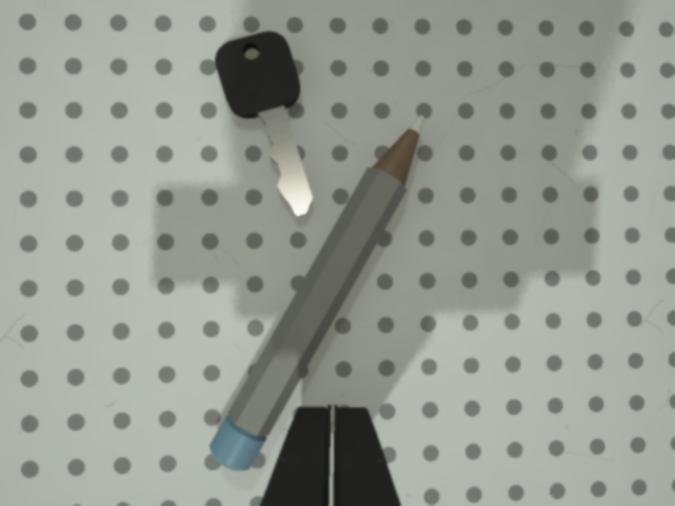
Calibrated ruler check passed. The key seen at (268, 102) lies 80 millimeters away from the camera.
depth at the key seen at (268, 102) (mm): 80
